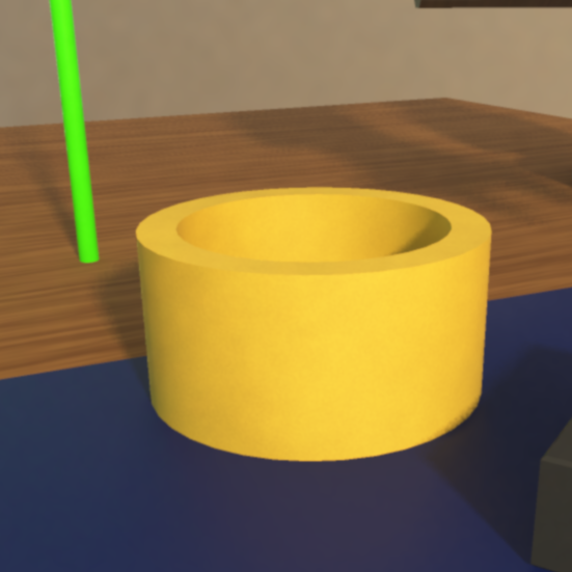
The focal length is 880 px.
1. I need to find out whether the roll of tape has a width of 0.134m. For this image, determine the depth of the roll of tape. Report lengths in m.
0.205m
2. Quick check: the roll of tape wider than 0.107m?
no
